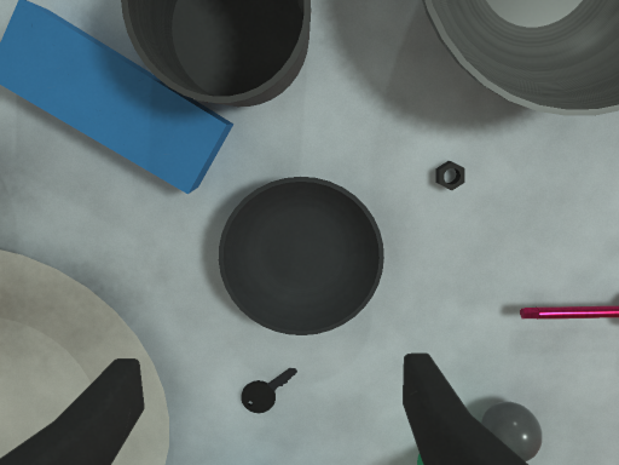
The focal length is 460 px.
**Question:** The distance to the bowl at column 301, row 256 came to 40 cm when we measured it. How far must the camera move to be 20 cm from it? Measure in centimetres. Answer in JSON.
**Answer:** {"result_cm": 20}

